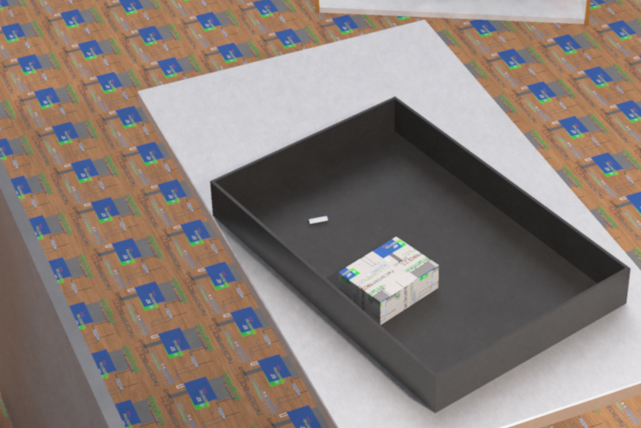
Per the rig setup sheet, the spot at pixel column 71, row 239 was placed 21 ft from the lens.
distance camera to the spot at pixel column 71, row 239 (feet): 21
